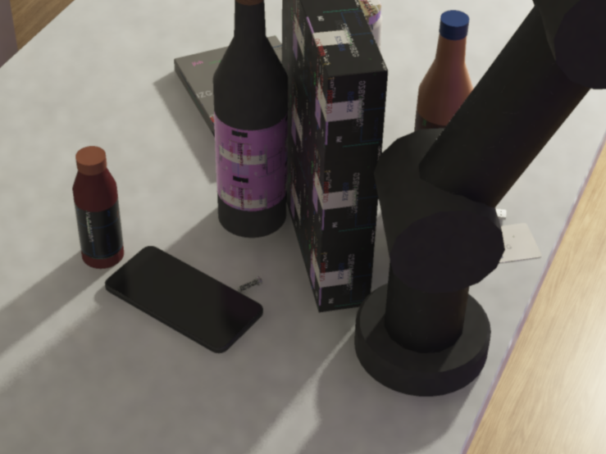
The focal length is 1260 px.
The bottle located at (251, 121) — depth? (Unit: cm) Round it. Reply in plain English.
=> I'd estimate 126 cm.
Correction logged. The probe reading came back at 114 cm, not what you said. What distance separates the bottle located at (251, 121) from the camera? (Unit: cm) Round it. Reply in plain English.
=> It's 114 cm away.
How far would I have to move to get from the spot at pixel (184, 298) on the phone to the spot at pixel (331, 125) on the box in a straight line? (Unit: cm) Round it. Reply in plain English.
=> It comes to 25 cm.
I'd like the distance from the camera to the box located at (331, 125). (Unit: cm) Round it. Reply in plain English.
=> It's 102 cm away.
